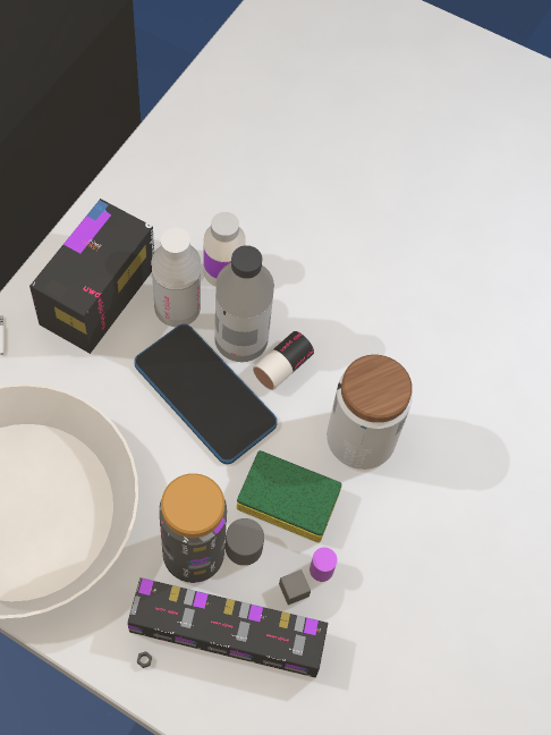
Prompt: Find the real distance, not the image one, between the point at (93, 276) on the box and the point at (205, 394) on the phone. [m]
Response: 0.171

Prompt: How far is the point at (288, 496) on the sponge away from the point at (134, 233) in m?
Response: 0.32

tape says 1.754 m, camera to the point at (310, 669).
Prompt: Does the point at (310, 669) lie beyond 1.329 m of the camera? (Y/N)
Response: Y

